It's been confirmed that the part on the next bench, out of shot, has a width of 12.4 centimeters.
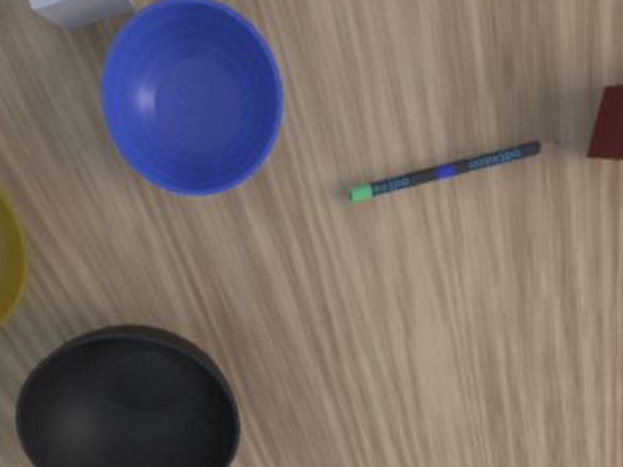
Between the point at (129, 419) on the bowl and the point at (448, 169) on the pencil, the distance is 31.2 centimeters.
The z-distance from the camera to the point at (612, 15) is 30.8 centimeters.
